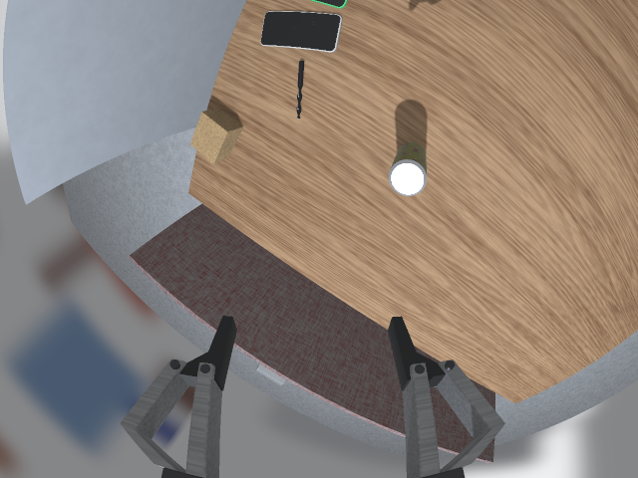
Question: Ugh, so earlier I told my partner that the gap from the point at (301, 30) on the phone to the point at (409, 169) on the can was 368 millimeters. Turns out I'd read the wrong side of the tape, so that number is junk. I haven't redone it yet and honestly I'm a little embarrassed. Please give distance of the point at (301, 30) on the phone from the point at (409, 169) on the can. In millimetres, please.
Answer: 323 millimeters.

